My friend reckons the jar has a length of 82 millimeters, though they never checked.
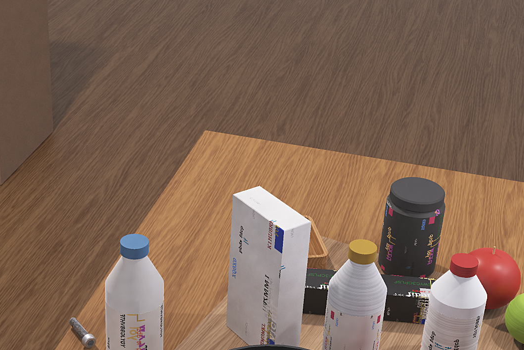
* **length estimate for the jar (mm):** 128
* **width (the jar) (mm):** 74
